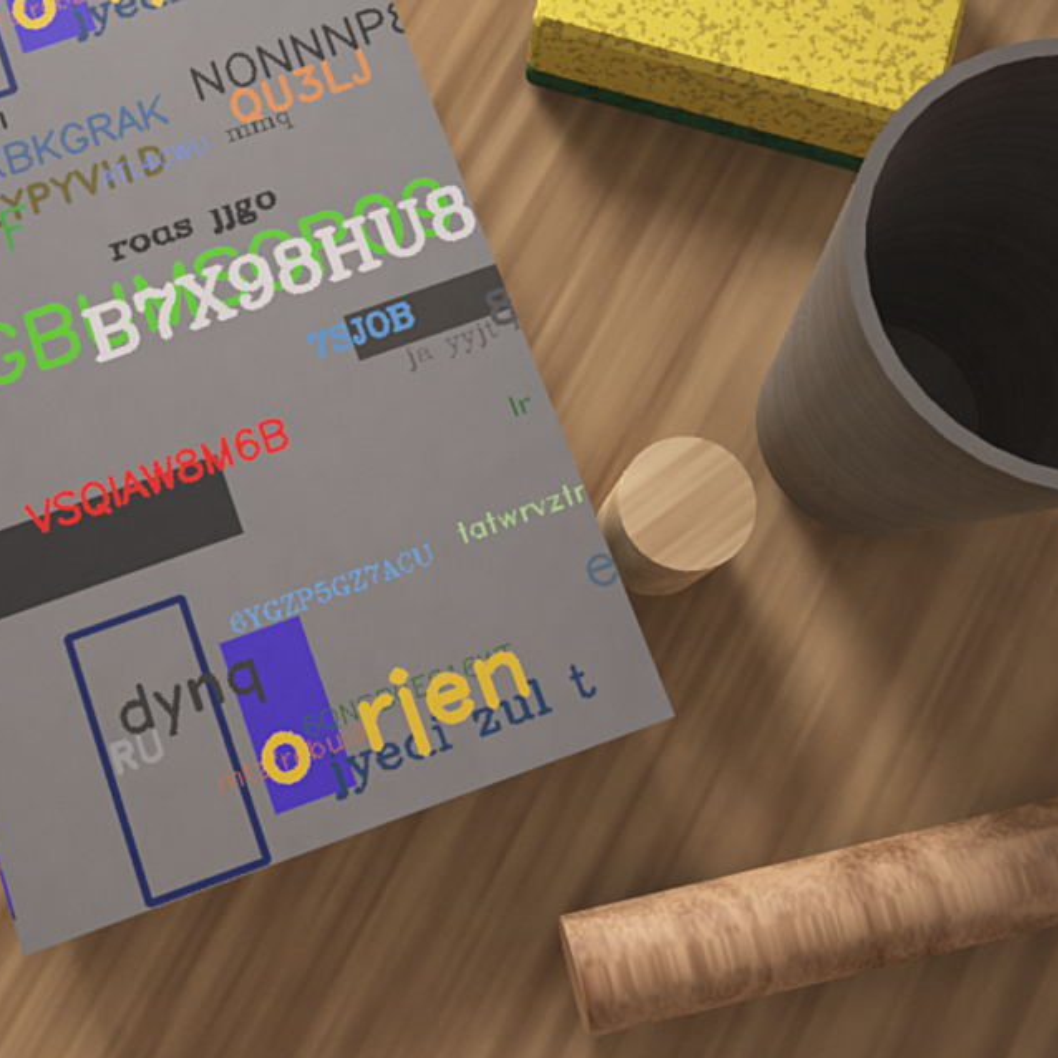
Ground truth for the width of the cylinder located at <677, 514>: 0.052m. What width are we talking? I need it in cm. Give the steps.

Physical span = 5.2 cm (given)
No estimate is needed, so the answer is 5.2 cm.
